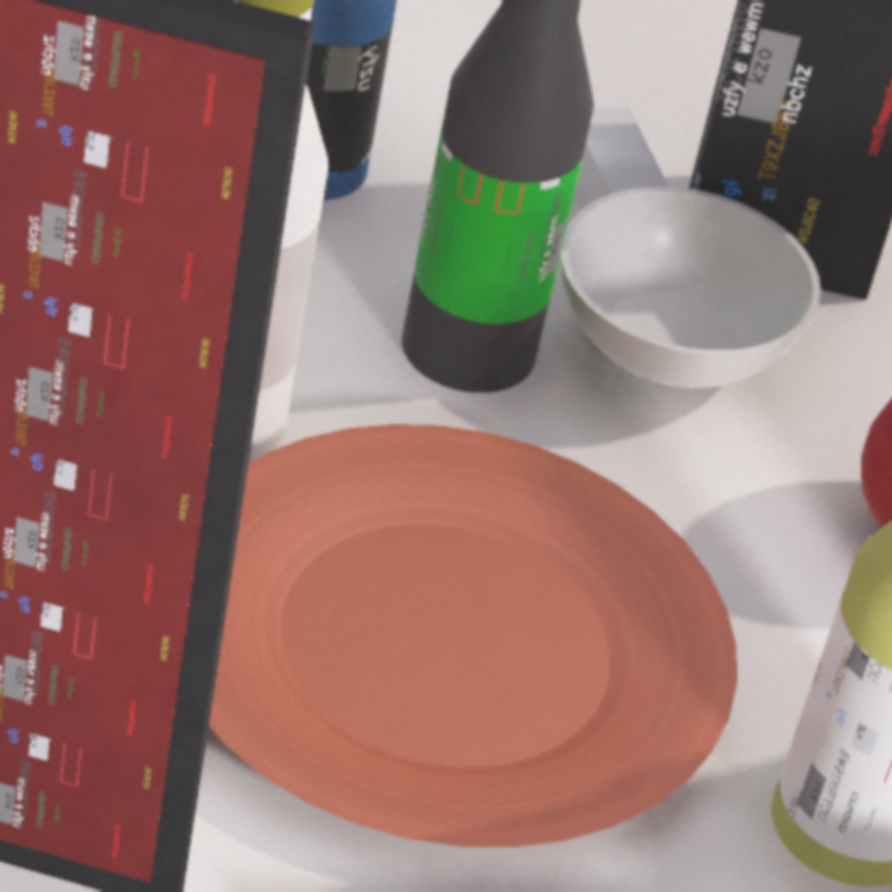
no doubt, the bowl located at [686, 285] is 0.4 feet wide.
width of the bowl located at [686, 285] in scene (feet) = 0.4
